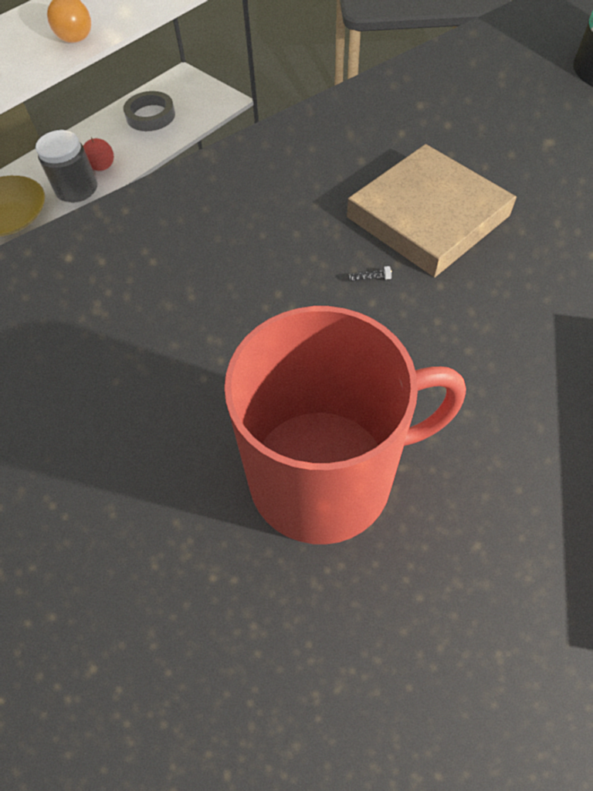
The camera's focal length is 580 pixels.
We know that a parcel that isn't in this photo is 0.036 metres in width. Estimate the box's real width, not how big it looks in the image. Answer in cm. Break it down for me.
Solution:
Distance ~ 46.5 cm
Edge pixels: (383, 173), (479, 240)
Span in pixels = sqrt((479 - 383)**2 + (240 - 173)**2) = 117 px
Actual span = distance * span in pixels / focal length = 46.5 * 117 / 580 = 9.4 cm
